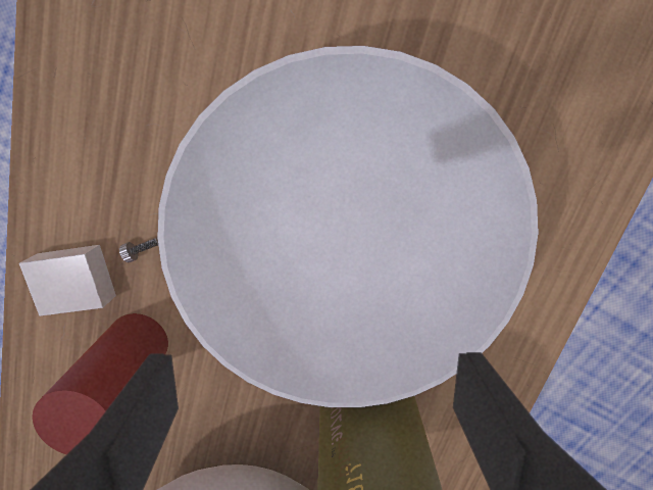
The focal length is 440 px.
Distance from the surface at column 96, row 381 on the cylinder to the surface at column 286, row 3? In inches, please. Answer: About 8.6 inches
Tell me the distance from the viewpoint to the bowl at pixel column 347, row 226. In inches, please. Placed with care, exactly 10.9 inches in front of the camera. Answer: 10.9 inches
